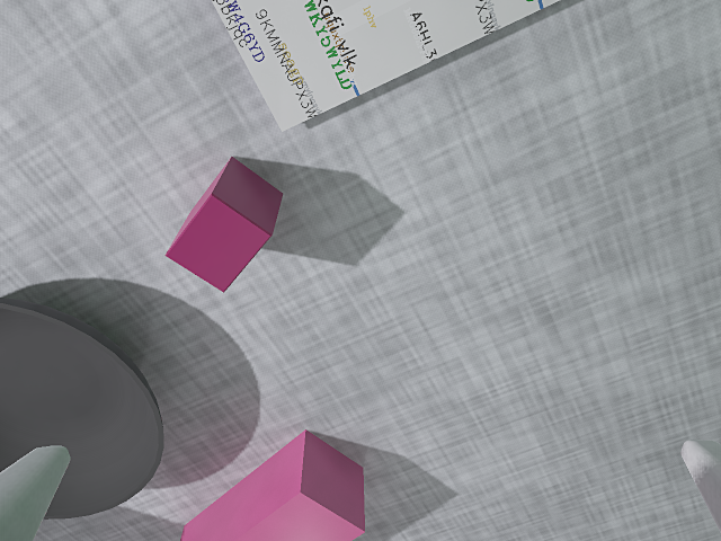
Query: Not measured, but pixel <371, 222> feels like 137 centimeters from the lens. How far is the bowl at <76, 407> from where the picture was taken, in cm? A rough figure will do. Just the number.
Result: 35
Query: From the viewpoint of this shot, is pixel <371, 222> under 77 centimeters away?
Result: Yep.
